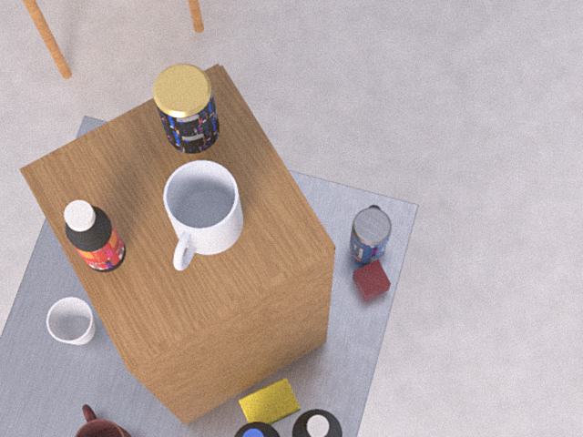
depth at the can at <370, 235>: 1.696 m.
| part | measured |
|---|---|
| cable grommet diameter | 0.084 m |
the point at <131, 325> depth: 1.189 m.
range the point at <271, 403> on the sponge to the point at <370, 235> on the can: 0.326 m.
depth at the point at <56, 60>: 2.669 m.
